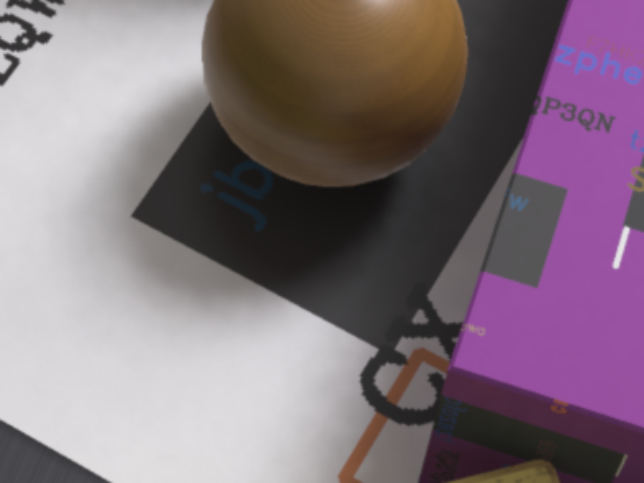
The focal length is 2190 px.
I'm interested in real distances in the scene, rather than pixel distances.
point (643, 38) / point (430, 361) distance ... 84mm.
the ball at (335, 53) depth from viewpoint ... 438mm.
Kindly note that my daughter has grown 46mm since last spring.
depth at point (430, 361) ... 466mm.
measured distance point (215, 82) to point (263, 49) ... 17mm.
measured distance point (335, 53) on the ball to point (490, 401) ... 81mm.
